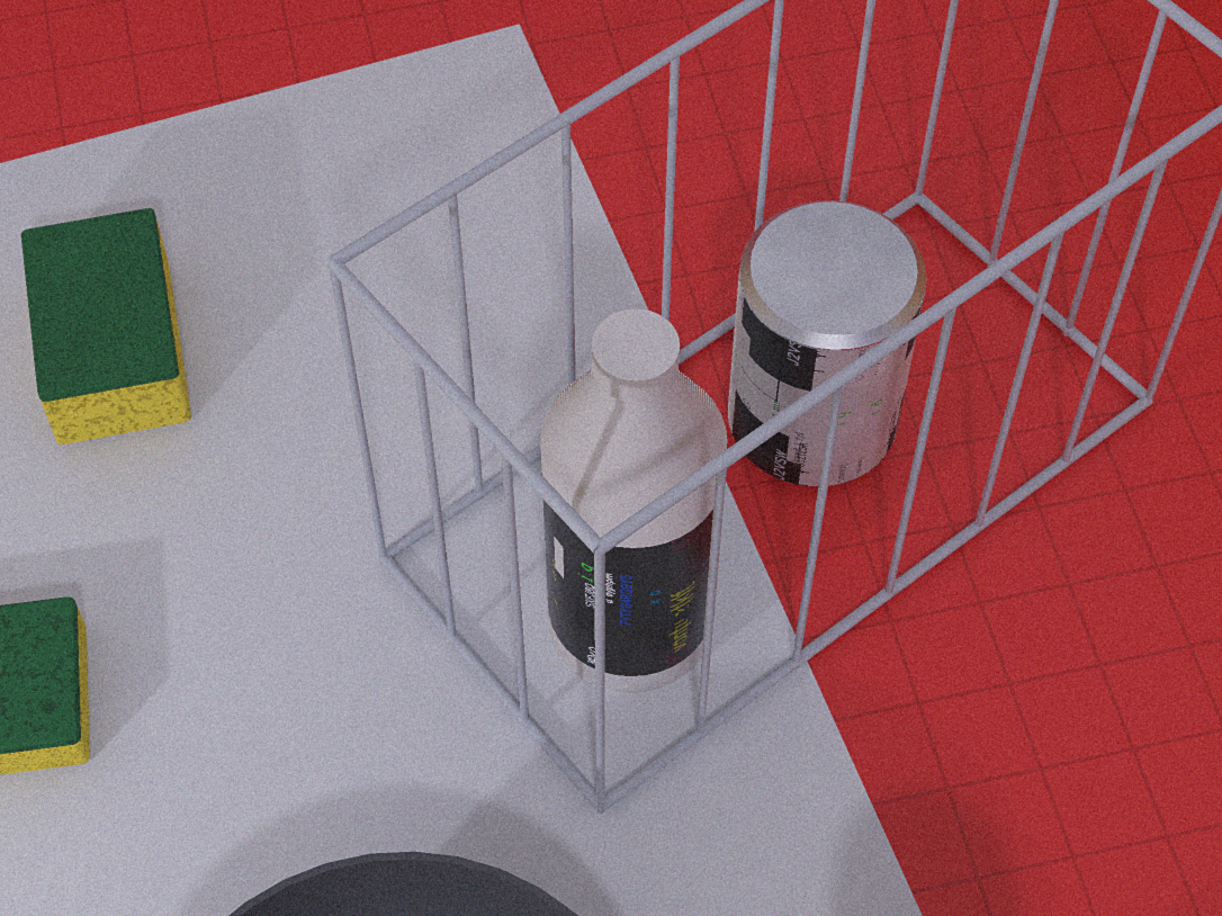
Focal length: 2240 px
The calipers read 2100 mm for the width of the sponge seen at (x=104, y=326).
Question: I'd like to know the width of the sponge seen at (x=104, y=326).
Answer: That 2100 mm doesn't fit this picture. I'd estimate 63 mm.

